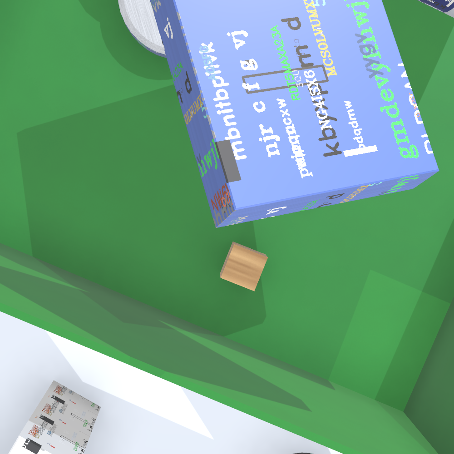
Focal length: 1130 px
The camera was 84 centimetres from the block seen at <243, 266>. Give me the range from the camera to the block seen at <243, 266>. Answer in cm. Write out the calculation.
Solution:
Distance: about 84.0 cm (as stated)
No estimate is needed, so the answer is 84.0 cm.
